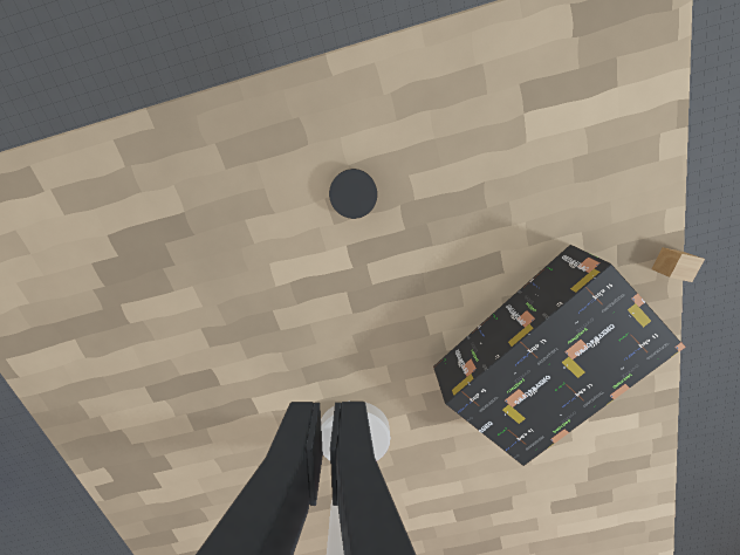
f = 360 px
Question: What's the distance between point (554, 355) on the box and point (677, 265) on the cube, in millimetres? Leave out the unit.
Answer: 161

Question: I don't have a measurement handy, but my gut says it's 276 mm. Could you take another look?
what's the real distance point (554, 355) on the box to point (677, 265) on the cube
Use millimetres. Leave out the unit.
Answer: 161

